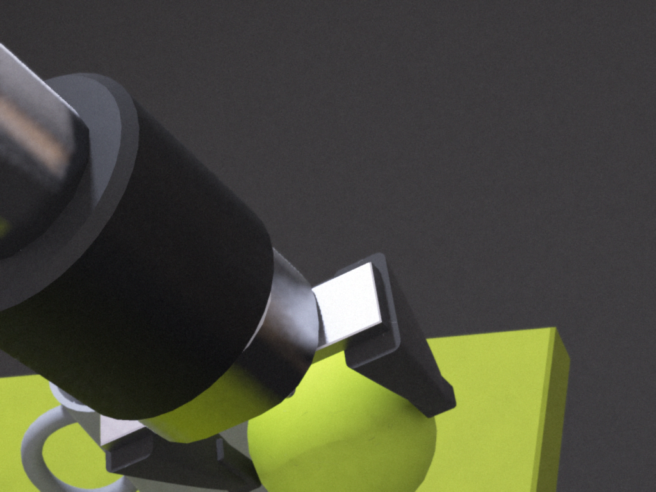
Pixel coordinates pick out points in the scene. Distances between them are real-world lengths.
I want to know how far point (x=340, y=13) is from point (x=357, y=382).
approximately 2.045 m
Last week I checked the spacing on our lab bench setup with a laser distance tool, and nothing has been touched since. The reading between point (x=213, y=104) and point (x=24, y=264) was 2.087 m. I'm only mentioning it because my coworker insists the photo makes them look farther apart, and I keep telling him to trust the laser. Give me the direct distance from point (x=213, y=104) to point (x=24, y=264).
2.087 m
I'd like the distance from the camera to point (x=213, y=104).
approximately 2.376 m
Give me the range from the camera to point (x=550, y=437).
approximately 0.615 m
